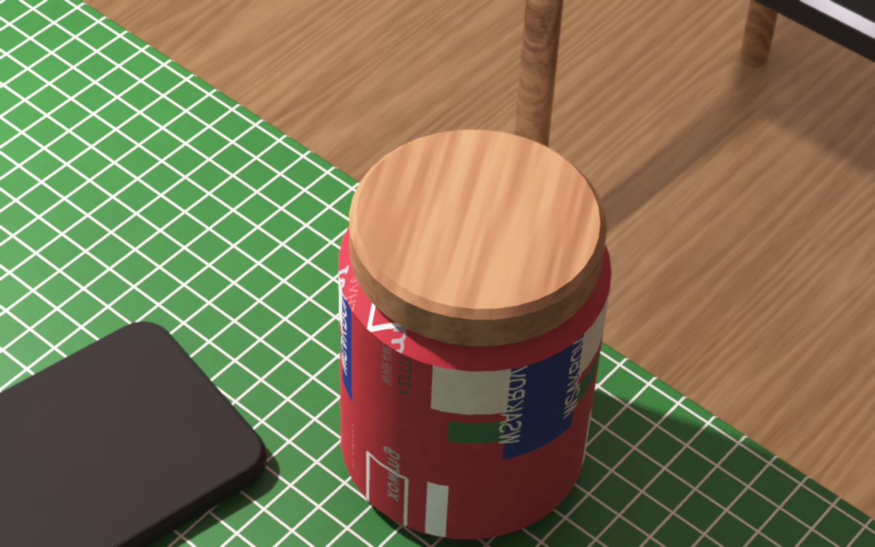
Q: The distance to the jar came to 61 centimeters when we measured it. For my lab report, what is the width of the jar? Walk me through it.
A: Distance ≈ 61.0 cm, as given
Opposite edges: (340, 334), (602, 334)
Size in the image = 602 − 340 = 262 px
Focal length ≈ 1940 px
True size = distance × size in the image ÷ focal length = 61.0 × 262 ÷ 1940 = 8.2 cm
